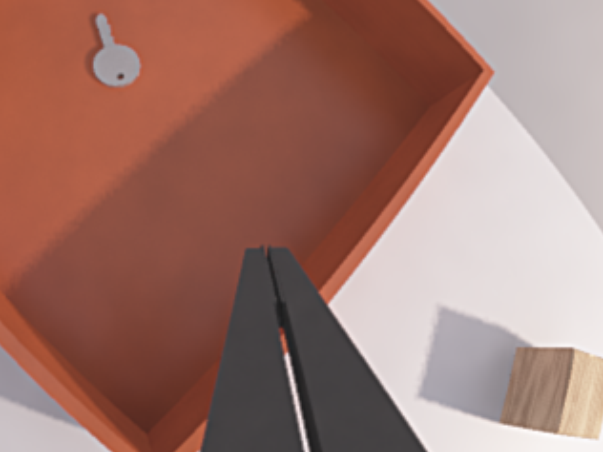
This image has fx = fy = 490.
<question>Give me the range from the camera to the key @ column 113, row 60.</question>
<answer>238 mm.</answer>
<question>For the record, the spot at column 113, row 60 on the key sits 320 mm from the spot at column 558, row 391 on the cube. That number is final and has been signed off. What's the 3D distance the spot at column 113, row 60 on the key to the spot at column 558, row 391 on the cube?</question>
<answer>320 mm.</answer>
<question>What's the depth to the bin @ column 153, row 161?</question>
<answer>238 mm.</answer>
